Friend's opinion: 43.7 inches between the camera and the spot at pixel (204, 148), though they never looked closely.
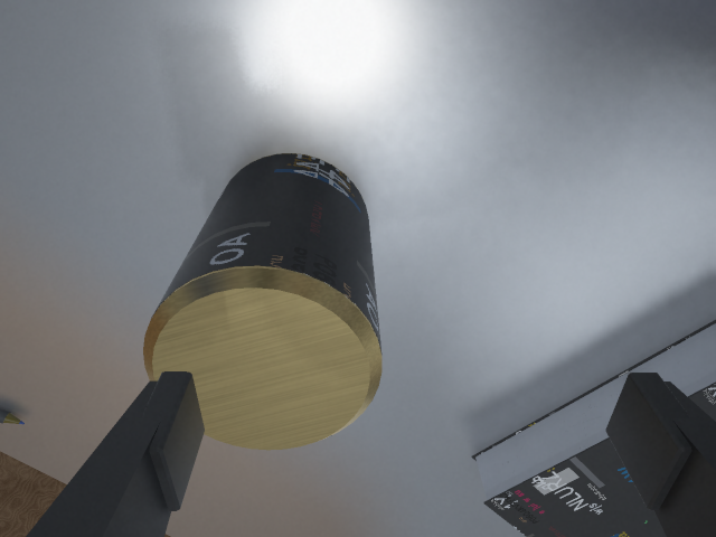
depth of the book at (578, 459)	11.4 inches.
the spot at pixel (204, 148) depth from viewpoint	8.9 inches.
